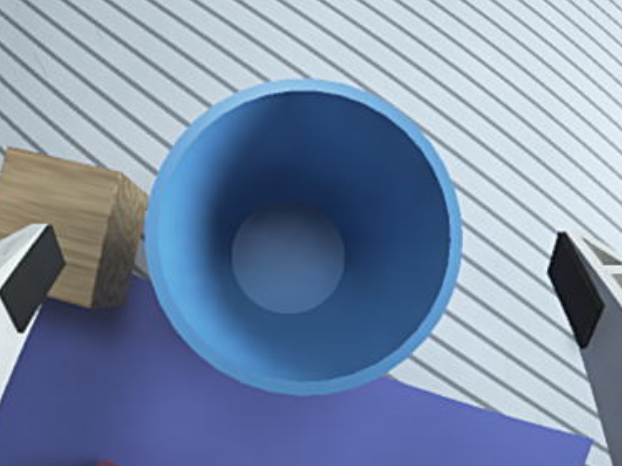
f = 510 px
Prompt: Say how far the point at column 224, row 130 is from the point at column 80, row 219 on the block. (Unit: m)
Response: 0.066 m

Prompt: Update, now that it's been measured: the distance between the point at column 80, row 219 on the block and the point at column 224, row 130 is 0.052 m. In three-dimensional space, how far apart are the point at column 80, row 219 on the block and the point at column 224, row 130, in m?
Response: 0.052 m

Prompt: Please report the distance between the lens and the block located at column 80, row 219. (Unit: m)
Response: 0.121 m

